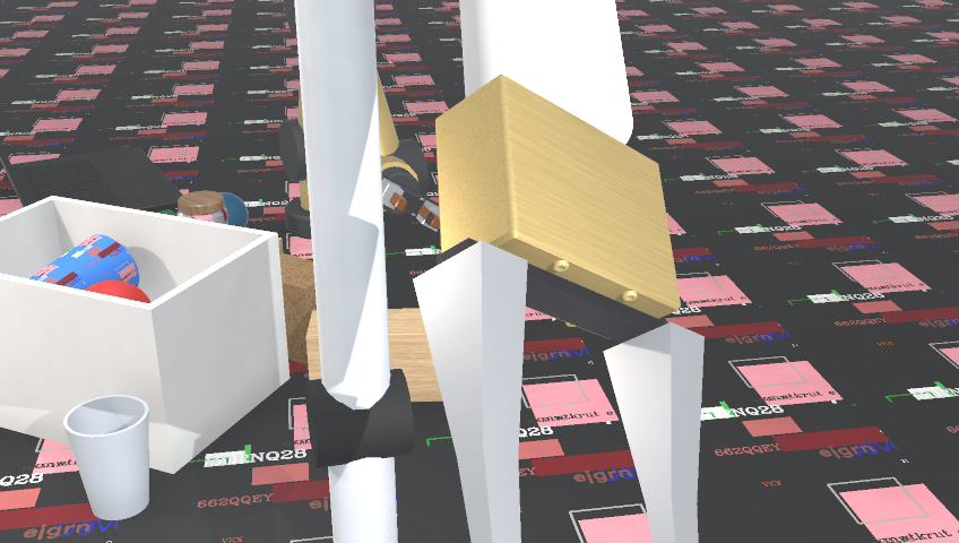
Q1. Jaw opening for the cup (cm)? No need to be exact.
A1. 6 centimeters

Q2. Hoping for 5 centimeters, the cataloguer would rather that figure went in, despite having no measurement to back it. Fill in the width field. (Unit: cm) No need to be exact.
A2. 6 centimeters

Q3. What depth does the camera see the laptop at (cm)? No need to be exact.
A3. 177 centimeters

